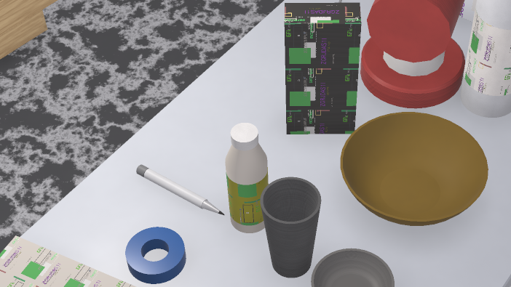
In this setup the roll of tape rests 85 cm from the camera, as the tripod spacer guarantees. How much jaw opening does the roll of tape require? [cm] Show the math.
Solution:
Depth: about 85.0 cm (from the question)
Opposite edges: (127, 262), (184, 248)
Apparent size = sqrt((184 - 127)^2 + (262 - 248)^2) = 59 px
Focal length: about 920 px
Actual size = depth * apparent size / focal length = 85.0 * 59 / 920 = 5.5 cm
